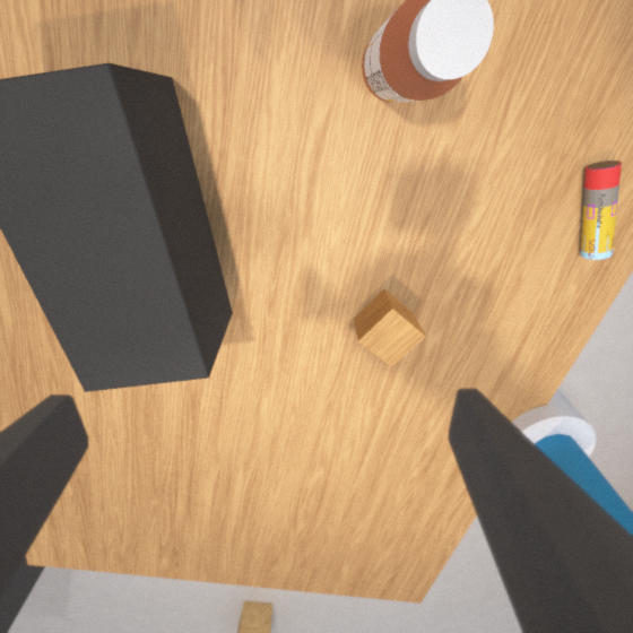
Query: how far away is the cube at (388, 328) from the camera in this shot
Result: roughly 0.308 meters
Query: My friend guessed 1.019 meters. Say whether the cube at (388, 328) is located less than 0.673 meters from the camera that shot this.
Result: yep
